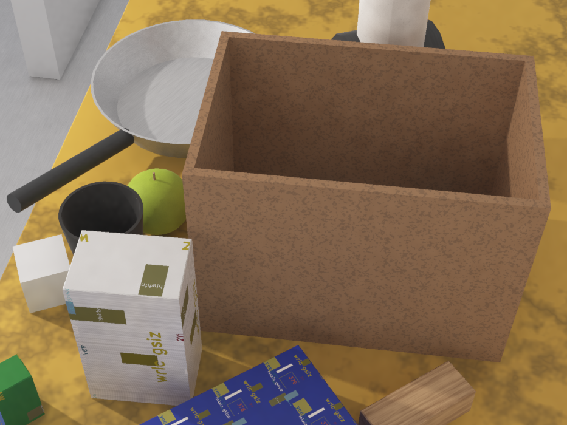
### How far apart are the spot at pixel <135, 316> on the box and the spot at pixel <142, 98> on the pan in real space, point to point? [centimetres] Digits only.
46

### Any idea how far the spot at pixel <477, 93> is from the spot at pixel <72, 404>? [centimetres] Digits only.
49.1

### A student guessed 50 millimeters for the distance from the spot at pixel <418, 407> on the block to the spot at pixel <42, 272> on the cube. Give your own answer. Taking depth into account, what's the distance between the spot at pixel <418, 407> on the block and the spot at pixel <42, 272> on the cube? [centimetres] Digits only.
38.5

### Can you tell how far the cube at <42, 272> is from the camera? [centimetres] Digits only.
90

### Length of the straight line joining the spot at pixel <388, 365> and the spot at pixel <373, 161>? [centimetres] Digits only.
22.3

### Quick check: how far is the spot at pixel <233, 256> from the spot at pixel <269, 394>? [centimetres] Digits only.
12.6

